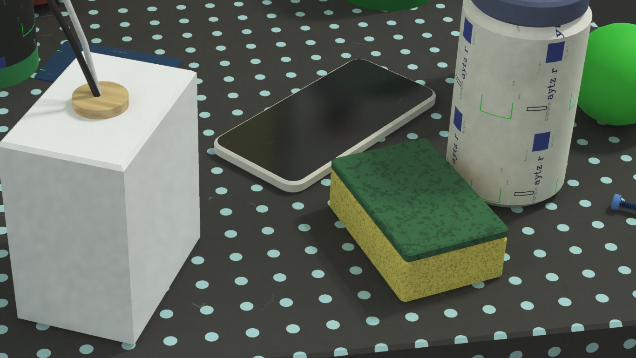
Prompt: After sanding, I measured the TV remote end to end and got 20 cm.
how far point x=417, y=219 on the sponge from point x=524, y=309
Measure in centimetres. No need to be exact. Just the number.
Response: 7

